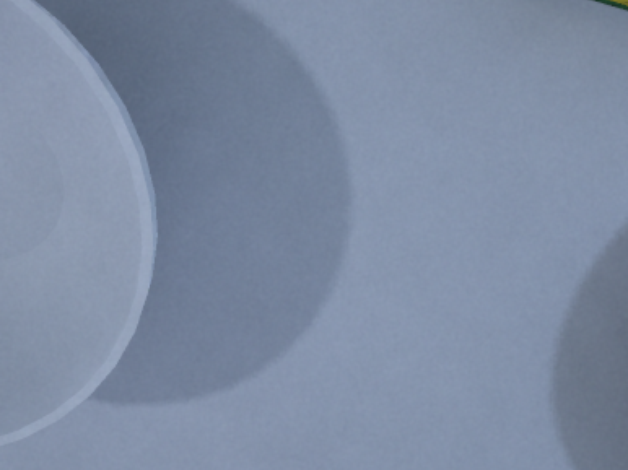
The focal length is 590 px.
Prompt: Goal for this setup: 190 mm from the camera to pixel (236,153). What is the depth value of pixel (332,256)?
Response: 223 mm.

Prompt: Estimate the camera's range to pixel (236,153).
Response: 212 mm.

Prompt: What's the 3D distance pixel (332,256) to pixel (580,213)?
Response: 94 mm.

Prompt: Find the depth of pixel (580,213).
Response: 219 mm.

